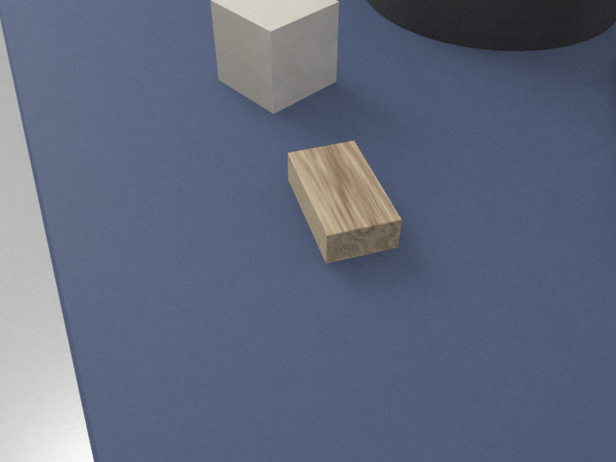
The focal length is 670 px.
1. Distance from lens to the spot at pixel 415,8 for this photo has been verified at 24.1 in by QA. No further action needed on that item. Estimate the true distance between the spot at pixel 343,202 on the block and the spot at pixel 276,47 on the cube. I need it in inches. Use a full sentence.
Between the spot at pixel 343,202 on the block and the spot at pixel 276,47 on the cube, the distance is 5.8 in.
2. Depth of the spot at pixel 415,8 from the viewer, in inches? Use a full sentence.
The camera is separated from the spot at pixel 415,8 by 24.1 in.
